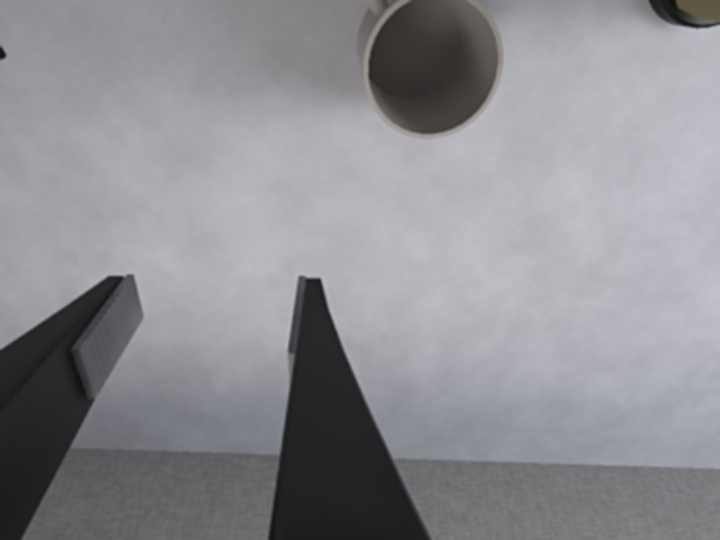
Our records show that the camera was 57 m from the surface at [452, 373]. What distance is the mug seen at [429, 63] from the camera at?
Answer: About 38.4cm.
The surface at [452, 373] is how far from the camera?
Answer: I think there's been a mix-up: it looks like 56.6cm, not 57 m.
